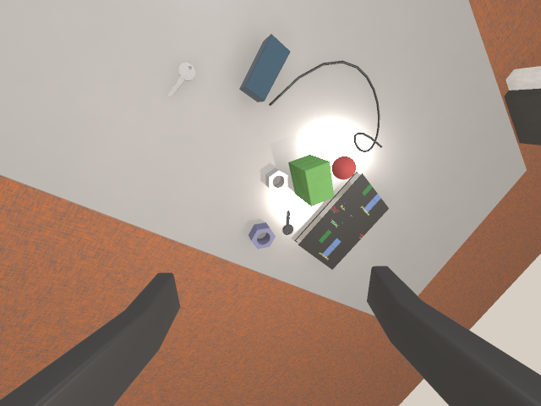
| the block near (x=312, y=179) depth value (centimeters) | 31.5 |
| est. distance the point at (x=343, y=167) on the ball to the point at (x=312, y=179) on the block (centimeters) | 7.6 |
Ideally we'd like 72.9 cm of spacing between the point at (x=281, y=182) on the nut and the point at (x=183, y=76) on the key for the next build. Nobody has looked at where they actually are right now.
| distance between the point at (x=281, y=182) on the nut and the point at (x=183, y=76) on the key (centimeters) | 19.7 |
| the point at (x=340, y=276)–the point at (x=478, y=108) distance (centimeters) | 46.9 |
